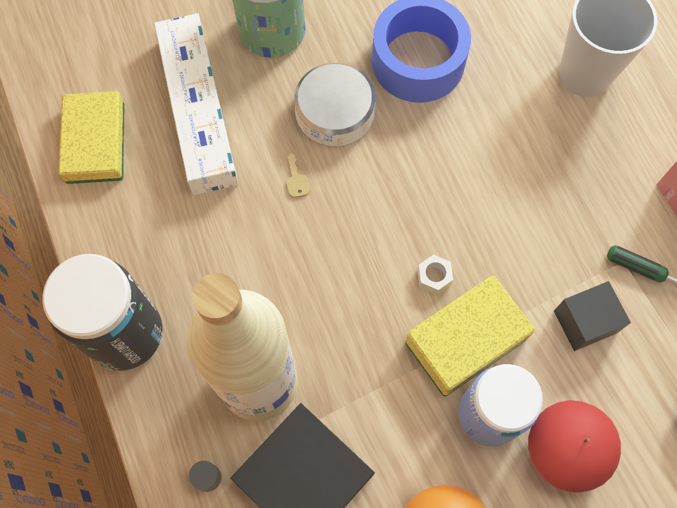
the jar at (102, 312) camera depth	0.708 meters.
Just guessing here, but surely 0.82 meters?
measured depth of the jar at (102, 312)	0.708 meters.
